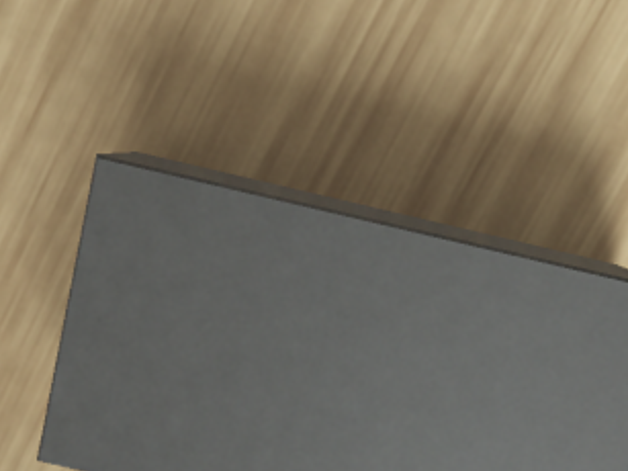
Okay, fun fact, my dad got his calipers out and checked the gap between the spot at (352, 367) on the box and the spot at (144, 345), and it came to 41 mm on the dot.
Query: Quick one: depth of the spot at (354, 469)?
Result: 159 mm
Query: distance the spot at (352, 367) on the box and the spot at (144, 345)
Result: 41 mm
